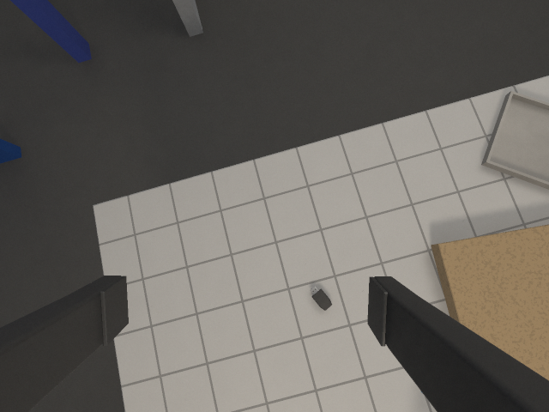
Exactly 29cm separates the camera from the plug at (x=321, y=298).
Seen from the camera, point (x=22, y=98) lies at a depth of 93.9cm.
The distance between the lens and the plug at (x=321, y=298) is 29cm.
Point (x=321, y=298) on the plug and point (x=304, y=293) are 1.6cm apart.
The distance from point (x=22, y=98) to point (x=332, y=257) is 109.3cm.
